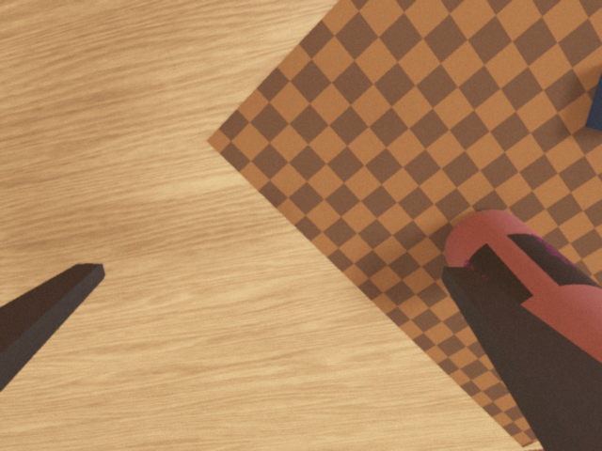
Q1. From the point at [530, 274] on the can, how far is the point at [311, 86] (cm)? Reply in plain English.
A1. About 15cm apart.

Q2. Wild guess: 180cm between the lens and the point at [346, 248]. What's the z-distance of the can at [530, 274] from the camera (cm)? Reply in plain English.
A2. 17cm from the camera.

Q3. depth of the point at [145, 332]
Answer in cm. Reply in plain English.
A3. I'd say 29.7cm.

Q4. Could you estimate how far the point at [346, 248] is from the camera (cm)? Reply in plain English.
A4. Roughly 25.4cm from the viewpoint.

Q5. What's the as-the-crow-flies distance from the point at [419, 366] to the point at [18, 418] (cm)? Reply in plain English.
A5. Just about 38.4cm.

